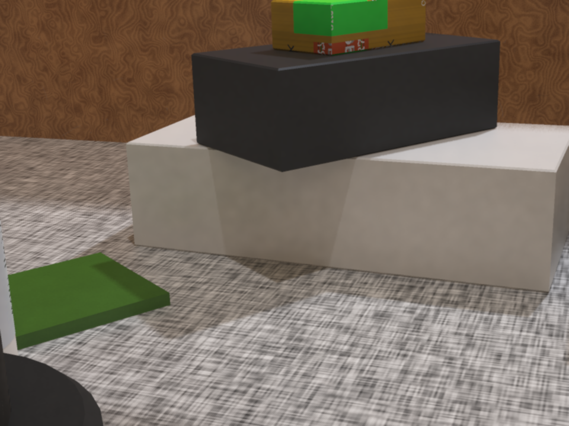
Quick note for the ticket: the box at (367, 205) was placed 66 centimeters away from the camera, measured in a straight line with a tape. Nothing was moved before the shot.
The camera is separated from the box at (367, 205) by 66 centimeters.
